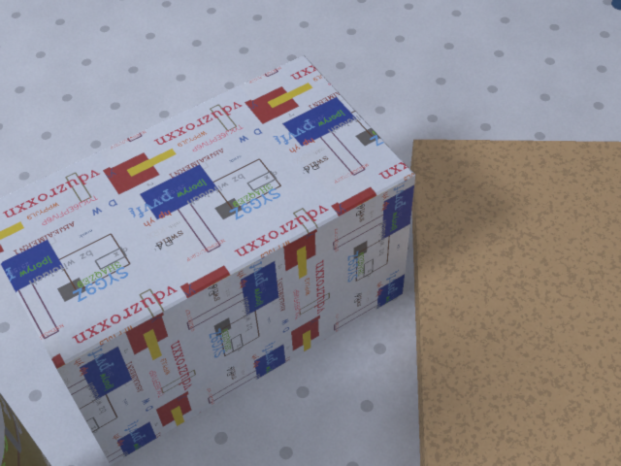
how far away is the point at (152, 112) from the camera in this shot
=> 0.426 metres.
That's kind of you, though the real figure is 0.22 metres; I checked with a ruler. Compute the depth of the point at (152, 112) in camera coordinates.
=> 0.22 metres.
